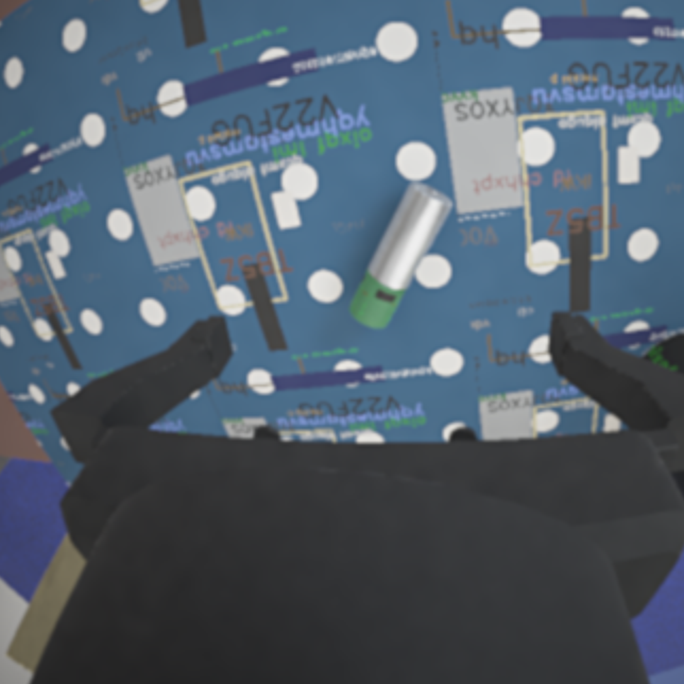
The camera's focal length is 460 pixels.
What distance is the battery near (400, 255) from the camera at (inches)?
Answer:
about 7.8 inches
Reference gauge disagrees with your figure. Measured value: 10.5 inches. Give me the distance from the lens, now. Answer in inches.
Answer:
10.5 inches
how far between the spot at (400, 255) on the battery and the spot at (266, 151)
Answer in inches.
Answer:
about 4.3 inches
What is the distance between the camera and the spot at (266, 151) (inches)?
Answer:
about 10.7 inches
